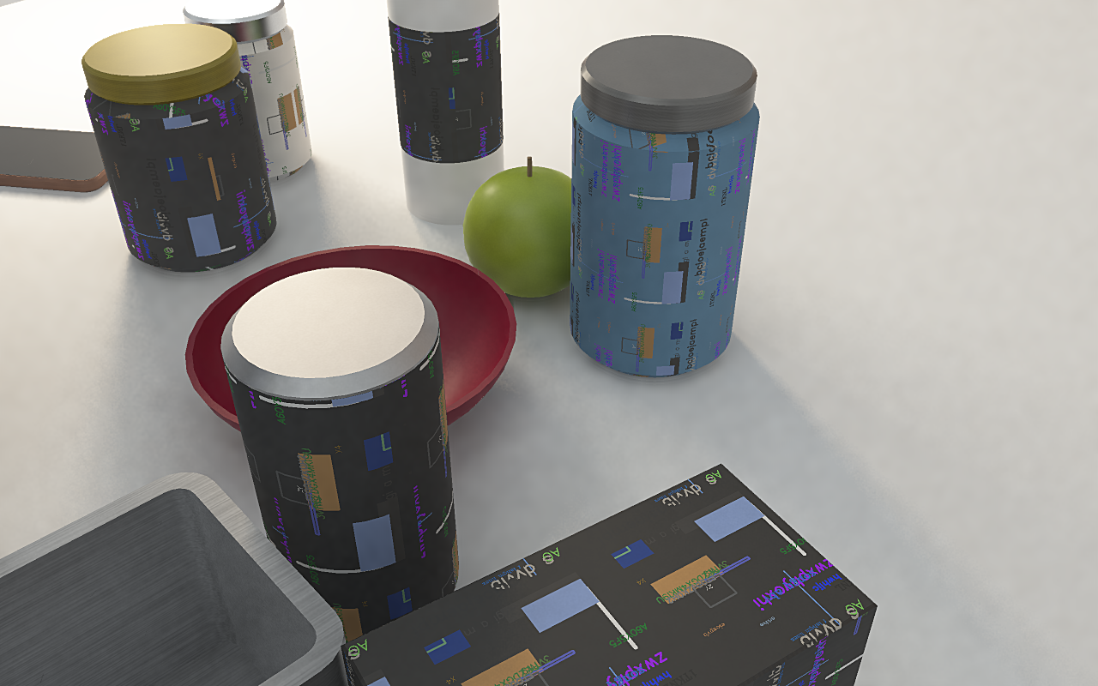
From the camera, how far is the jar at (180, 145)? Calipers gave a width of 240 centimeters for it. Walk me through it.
240 centimeters can't be right, so I'll go by the picture.
Actual span ≈ 7.9 cm
Endpoints: (103, 163), (259, 131)
Apparent span = √((259 - 103)² + (163 - 131)²) = 159 px
Focal length ≈ 1020 px
Depth = focal length × actual span / apparent span = 1020 × 7.9 / 159 = 50.7 cm
